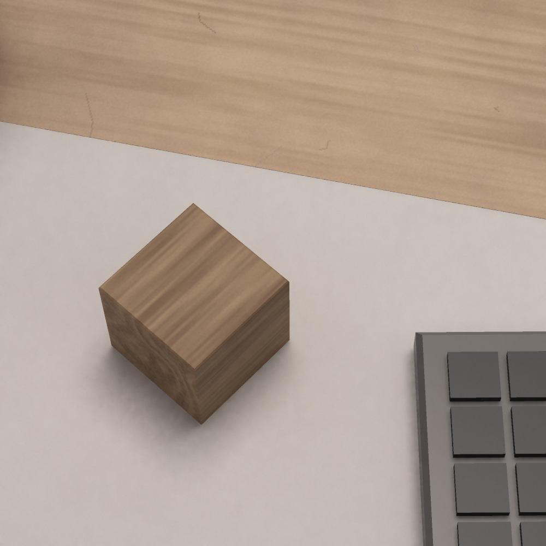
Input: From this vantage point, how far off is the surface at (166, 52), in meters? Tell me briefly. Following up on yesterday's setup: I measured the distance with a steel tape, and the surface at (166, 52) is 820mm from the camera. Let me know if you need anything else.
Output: No need to estimate: it's 0.82 metres.
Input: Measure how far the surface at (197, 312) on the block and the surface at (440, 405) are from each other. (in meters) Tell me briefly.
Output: 0.115 metres
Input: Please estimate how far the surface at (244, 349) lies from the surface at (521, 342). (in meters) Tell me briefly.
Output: 0.124 metres
